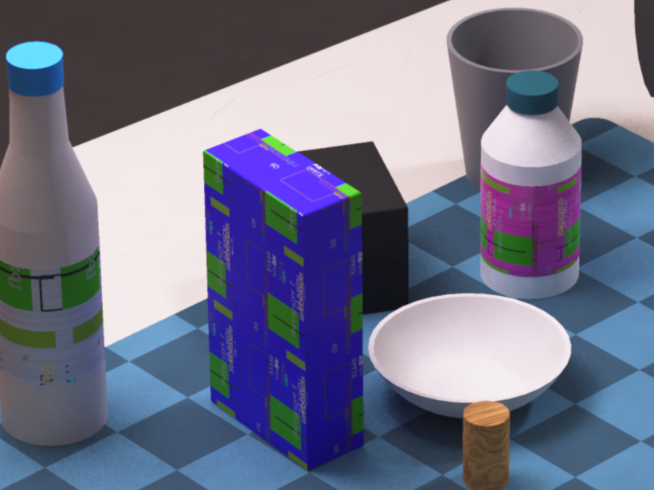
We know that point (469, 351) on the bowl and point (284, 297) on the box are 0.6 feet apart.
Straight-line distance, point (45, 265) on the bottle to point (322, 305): 0.5 feet.
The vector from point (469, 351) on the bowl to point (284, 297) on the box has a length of 0.6 feet.
